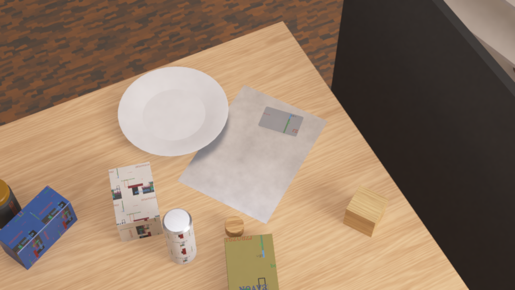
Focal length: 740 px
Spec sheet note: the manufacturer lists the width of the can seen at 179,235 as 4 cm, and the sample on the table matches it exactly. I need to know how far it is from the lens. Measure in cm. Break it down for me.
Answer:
True span = 4.0 cm (from the question)
Edge pixels: (165, 238), (194, 233)
Span in the image = sqrt((194 - 165)^2 + (238 - 233)^2) = 29 px
Depth = focal length * true span / span in the image = 740 * 4.0 / 29 = 102.1 cm
